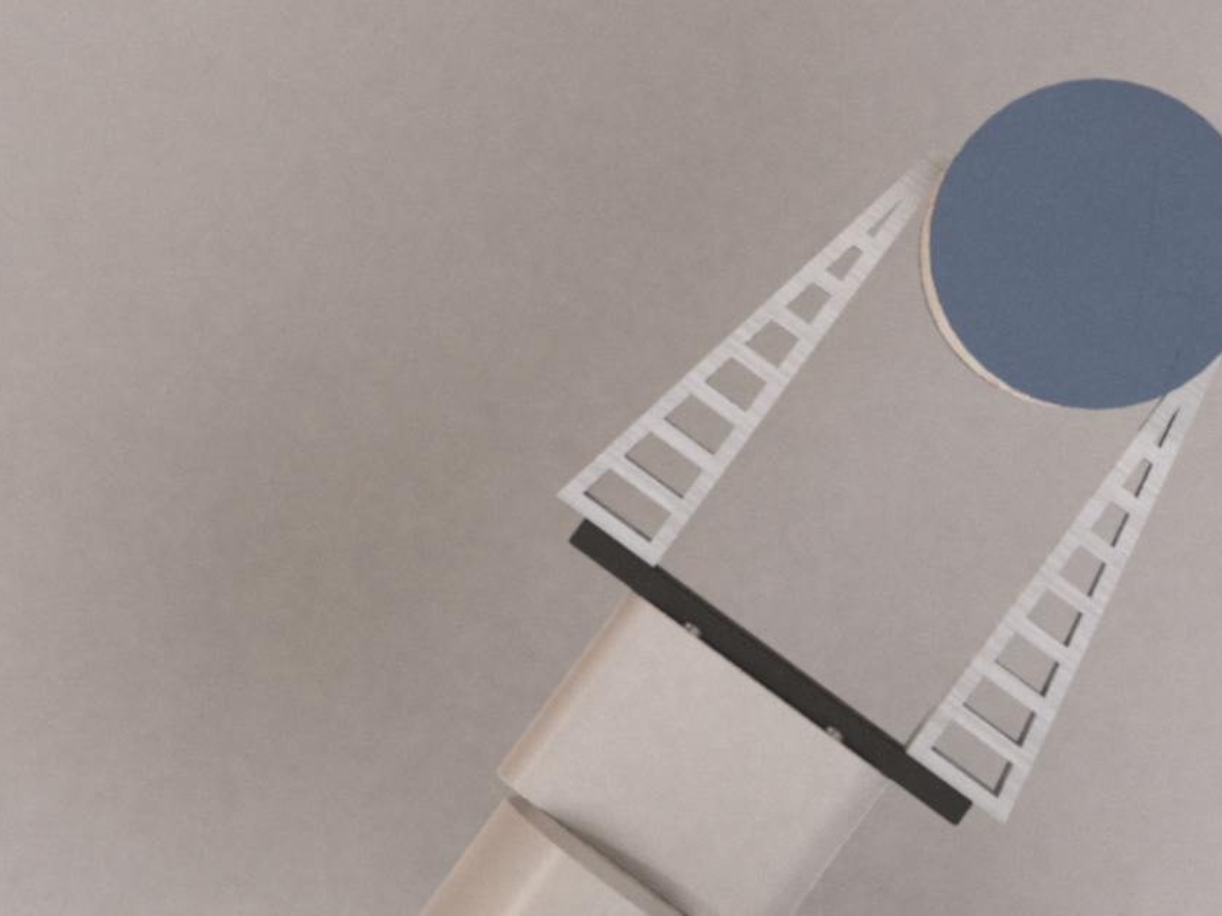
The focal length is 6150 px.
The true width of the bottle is 62mm.
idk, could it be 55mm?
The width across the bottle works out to 62mm.
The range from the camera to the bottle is 1119mm.
